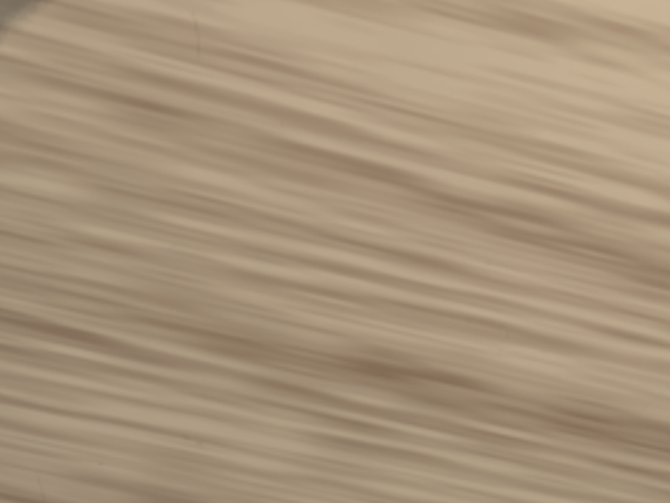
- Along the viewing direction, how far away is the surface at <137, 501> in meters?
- Maybe 0.614 meters.
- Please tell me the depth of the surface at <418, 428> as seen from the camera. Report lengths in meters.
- It's about 0.611 meters away.
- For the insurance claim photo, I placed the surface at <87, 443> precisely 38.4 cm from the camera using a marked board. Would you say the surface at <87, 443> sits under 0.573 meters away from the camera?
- Yes
